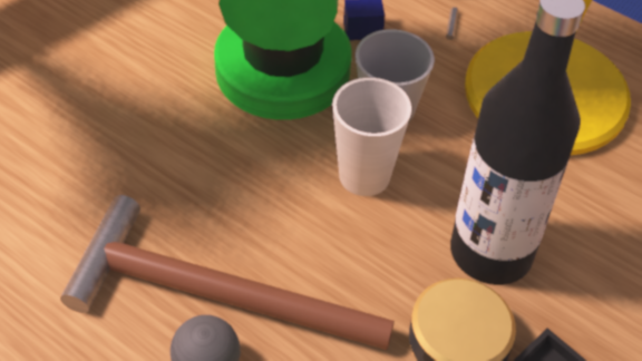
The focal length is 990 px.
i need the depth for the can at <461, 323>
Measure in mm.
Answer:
810 millimetres.
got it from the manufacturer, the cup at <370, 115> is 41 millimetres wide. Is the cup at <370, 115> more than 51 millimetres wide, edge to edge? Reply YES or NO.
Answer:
NO.
